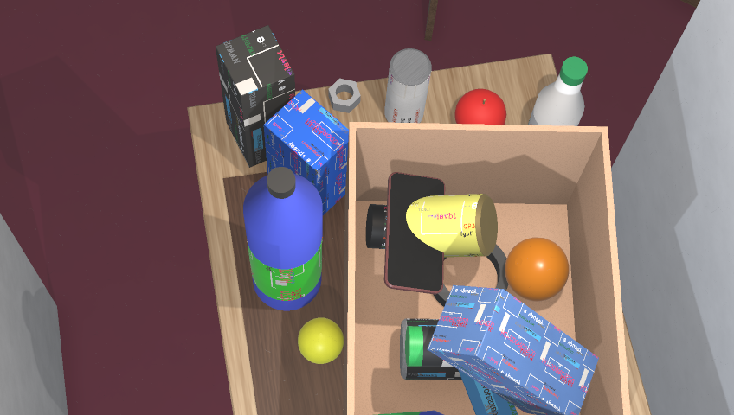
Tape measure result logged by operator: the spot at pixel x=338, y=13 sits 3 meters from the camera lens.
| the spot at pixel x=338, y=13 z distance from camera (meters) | 3 |
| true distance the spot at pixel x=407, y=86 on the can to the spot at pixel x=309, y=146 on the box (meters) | 0.2 |
